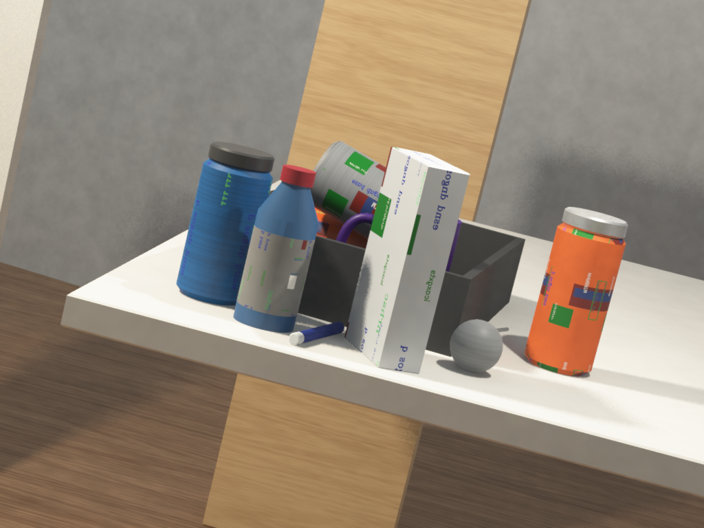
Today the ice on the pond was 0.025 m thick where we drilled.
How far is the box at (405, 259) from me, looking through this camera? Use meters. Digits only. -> 1.43
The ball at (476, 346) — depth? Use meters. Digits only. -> 1.49
